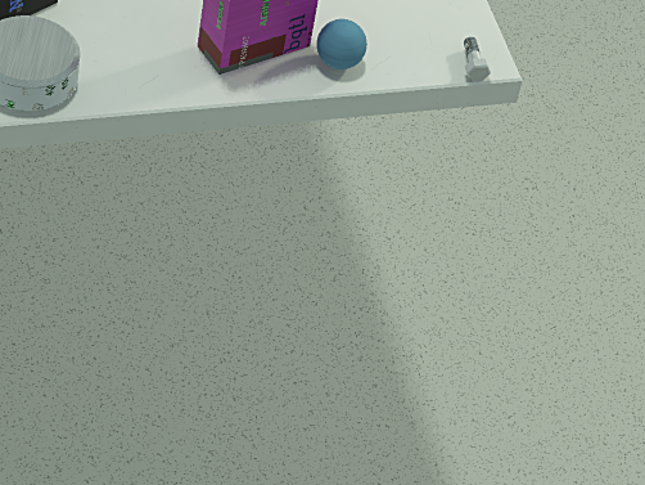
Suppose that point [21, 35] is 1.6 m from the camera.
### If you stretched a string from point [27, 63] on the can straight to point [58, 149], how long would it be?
~0.8 m

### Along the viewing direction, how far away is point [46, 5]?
~1.66 m

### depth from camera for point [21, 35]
1.6 m

